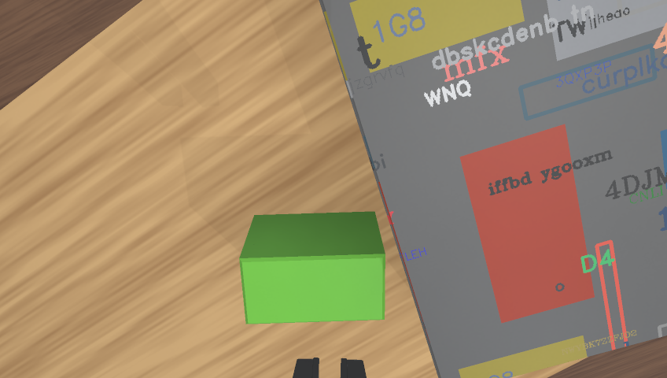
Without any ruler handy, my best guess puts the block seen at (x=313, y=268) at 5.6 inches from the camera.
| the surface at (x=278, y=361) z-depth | 8.5 inches |
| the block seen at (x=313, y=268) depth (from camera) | 6.2 inches |
